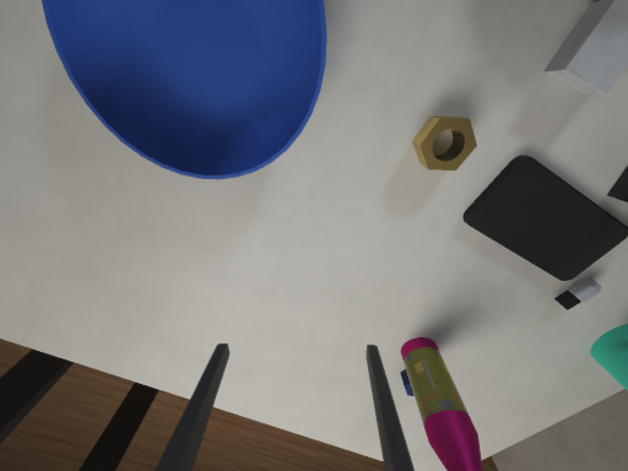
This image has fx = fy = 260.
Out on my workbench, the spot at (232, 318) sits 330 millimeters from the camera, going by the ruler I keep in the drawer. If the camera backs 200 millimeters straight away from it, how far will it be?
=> 530 millimeters.
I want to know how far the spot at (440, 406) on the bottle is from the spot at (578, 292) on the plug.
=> 194 millimeters.
